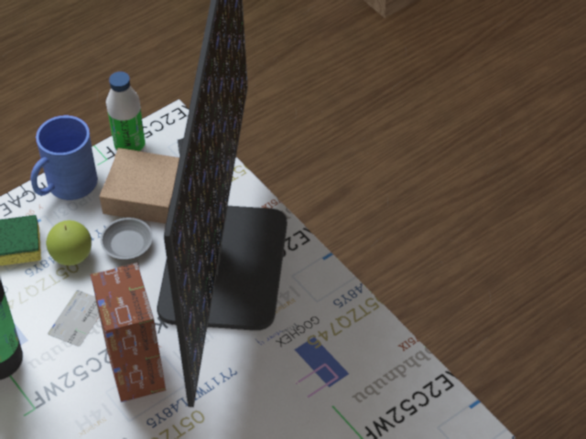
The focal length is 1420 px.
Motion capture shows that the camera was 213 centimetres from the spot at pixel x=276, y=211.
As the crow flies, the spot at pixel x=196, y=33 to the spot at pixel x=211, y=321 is 142 centimetres.
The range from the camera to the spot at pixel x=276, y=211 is 213 centimetres.
